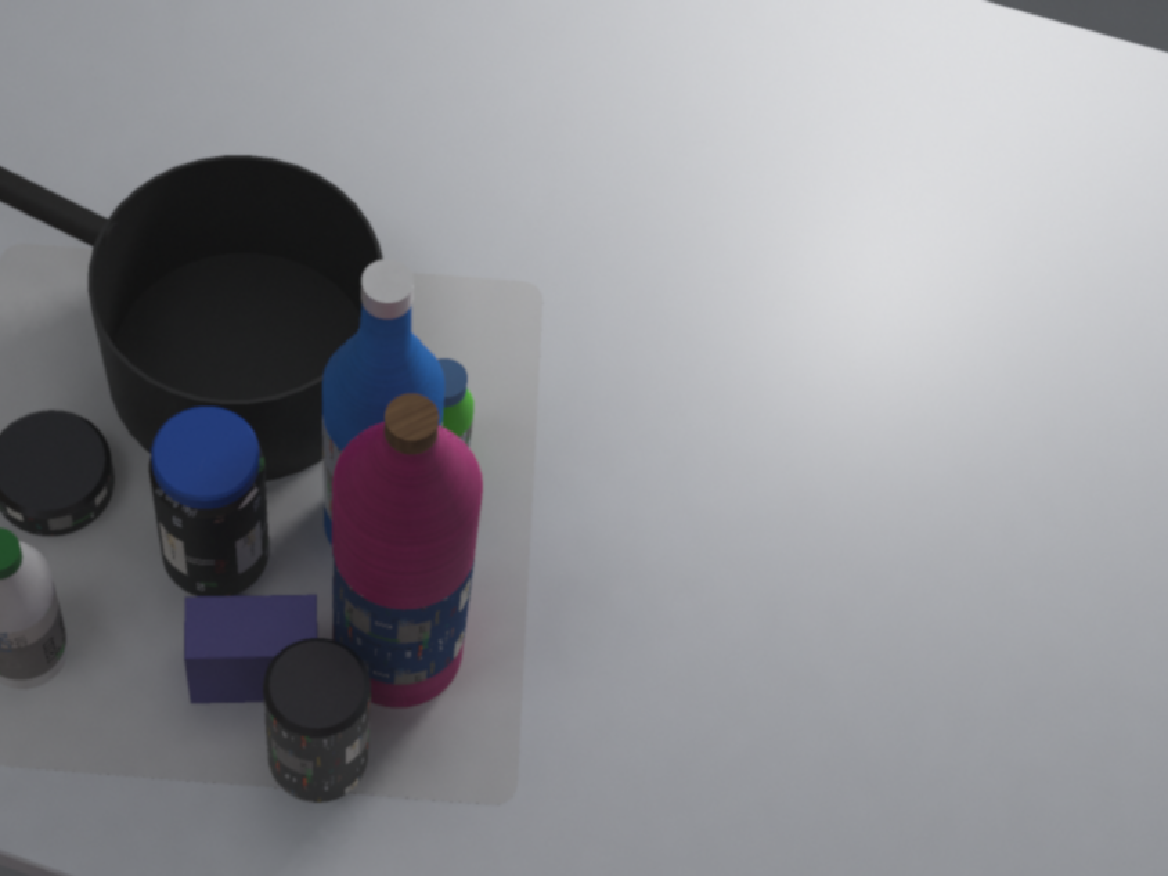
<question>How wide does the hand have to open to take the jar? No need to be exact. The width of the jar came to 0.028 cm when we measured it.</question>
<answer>About 7 cm, going by the photo. Is 0.028 cm a typo?</answer>
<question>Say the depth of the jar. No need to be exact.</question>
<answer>roughly 141 cm</answer>
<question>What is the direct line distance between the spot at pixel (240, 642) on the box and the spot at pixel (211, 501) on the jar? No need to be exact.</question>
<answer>roughly 10 cm</answer>
